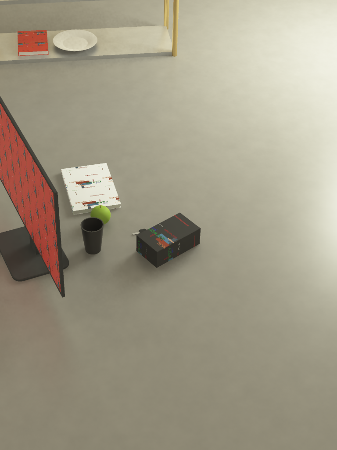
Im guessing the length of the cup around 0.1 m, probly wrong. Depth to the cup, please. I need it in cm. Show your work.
Actual size ≈ 10.9 cm
Edges: (92, 217), (92, 254)
Apparent size = 254 − 217 = 37 px
Focal length ≈ 870 px
Depth = focal length × actual size ÷ apparent size = 870 × 10.9 ÷ 37 = 256.3 cm
